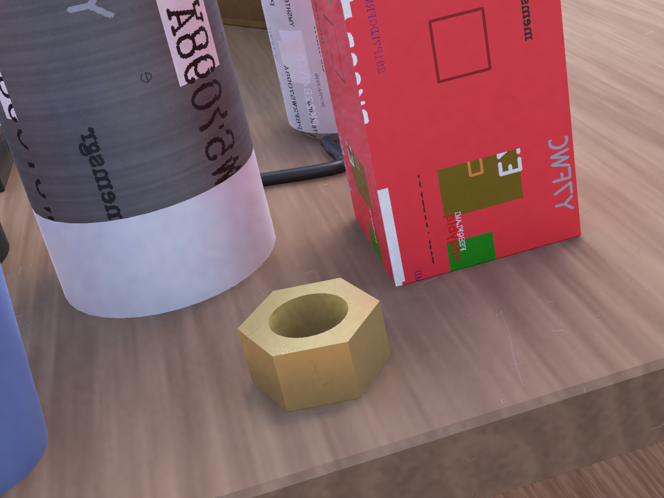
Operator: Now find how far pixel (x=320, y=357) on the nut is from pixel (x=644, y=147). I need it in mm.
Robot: My estimate is 196 millimetres.
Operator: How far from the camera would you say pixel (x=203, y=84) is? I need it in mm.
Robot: Somewhere near 338 millimetres.
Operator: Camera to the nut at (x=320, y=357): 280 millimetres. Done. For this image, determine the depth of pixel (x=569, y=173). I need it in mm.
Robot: Depth: 335 millimetres.
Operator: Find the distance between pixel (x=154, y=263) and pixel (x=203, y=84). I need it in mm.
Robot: I get 66 millimetres.
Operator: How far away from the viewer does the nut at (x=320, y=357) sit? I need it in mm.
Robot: Based on your figure, 280 millimetres.
